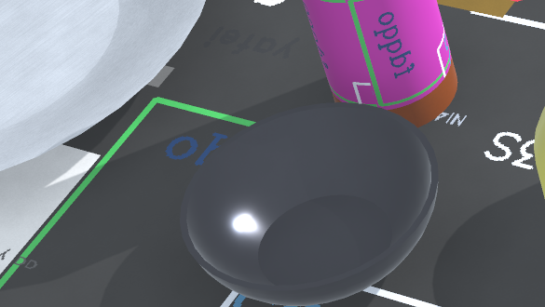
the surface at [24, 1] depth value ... 129.5 cm
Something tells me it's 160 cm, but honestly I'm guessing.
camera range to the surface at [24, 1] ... 129.5 cm
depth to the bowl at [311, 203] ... 113.4 cm
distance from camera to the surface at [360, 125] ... 112.9 cm
